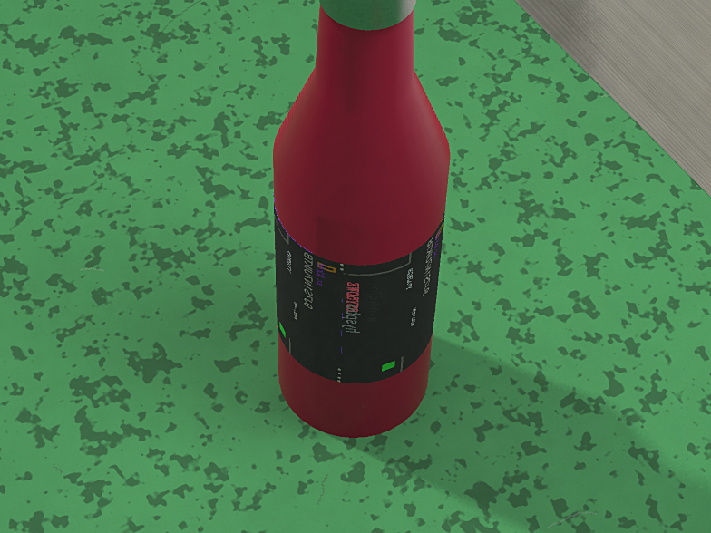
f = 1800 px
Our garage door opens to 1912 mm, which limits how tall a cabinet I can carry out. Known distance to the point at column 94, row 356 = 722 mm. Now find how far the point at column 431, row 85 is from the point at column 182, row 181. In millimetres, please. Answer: 123 mm
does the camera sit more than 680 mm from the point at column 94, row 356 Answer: yes
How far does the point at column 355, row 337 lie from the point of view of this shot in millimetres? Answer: 645 mm
